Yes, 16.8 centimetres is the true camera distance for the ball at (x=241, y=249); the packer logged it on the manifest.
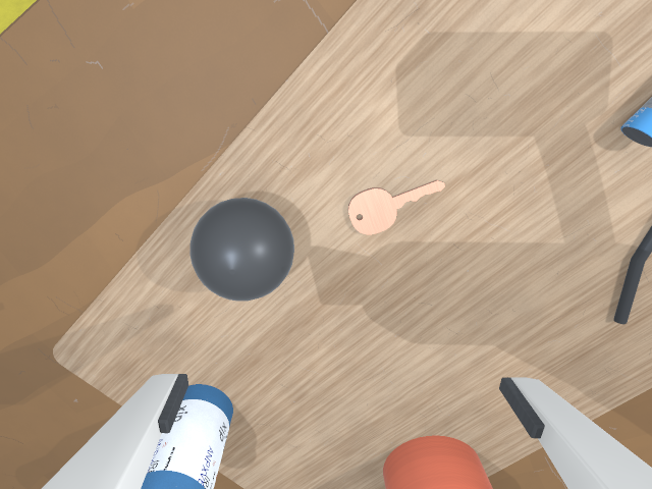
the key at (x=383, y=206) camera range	21.4 centimetres
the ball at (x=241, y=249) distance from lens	16.8 centimetres
